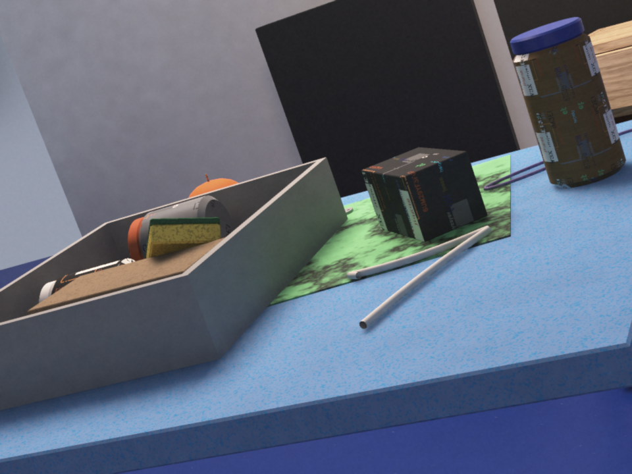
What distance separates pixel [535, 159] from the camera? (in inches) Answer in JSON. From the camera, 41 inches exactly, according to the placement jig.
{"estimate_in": 41}

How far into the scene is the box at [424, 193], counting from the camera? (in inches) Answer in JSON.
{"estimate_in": 35}

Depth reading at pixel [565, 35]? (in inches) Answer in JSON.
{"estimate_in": 34}

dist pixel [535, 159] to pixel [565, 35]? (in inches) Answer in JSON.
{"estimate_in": 8}

